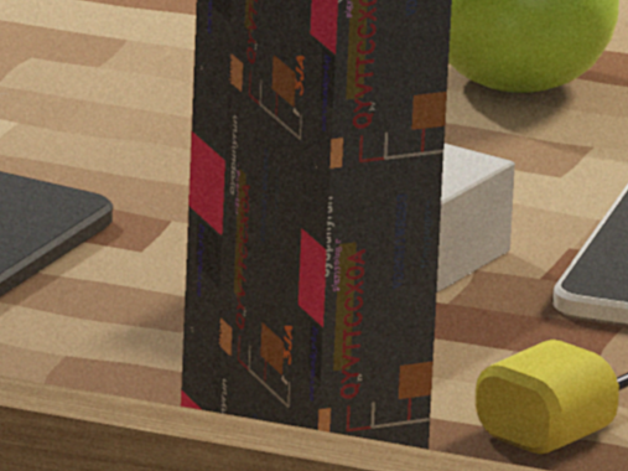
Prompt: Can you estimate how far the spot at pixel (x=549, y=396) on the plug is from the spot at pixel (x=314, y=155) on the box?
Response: 0.15 m

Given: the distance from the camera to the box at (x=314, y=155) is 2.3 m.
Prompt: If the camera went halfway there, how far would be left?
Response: 1.15 m

